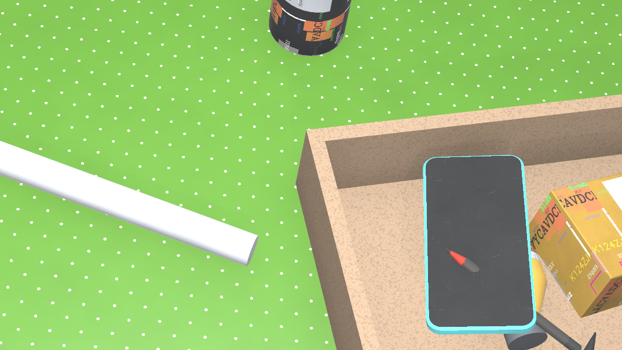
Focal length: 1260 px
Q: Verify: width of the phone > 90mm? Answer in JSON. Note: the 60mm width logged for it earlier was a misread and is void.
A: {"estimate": false}
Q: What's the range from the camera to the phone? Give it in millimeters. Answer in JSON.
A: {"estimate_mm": 915}
